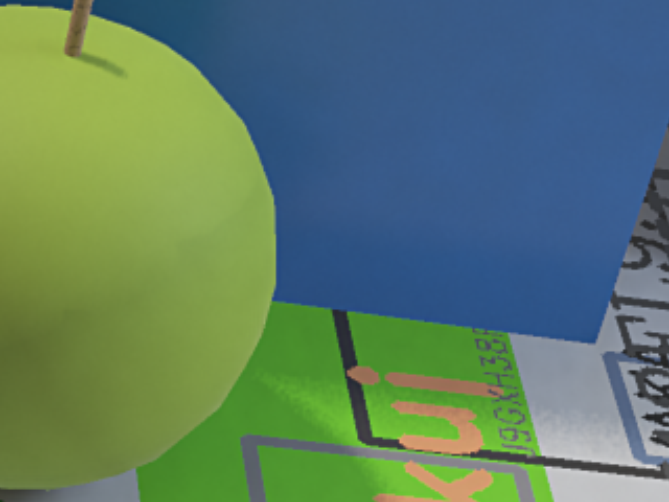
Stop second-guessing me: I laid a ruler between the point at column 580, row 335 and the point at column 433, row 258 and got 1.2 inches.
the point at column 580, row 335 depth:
23.5 inches.
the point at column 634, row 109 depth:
22.6 inches.
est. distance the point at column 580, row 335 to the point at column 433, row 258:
1.2 inches.
